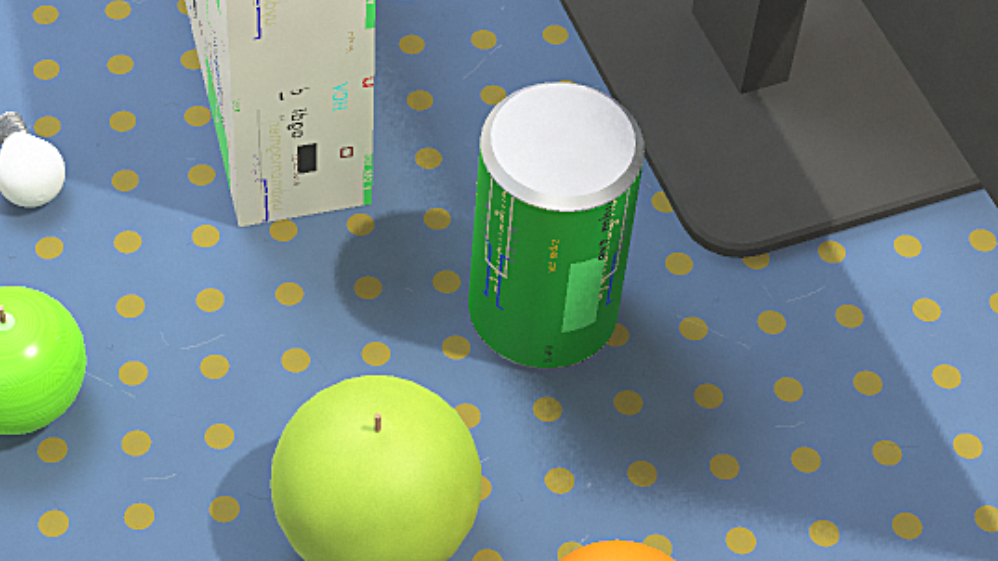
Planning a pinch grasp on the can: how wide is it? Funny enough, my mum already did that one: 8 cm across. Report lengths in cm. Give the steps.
Physical size ≈ 8.0 cm (as stated)
Answer: 8.0 cm
